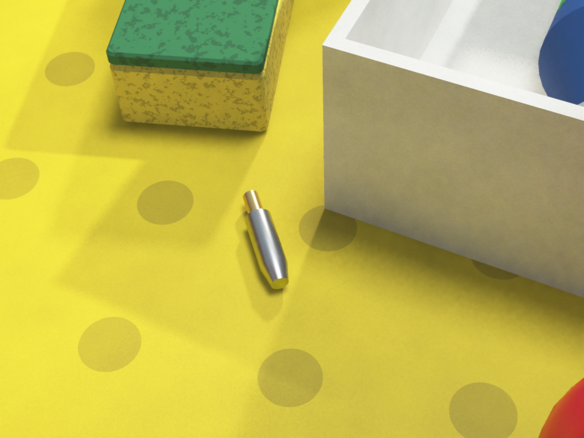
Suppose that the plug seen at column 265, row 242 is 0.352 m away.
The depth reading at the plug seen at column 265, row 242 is 0.352 m.
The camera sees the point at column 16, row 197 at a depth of 0.384 m.
